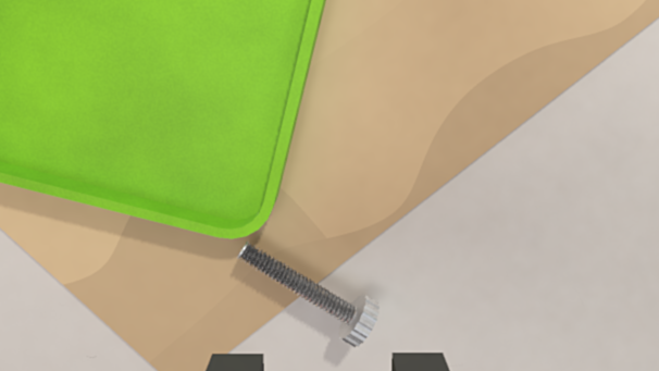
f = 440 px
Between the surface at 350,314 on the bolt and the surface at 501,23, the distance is 0.118 m.
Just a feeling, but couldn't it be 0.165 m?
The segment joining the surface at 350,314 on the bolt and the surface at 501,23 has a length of 0.118 m.
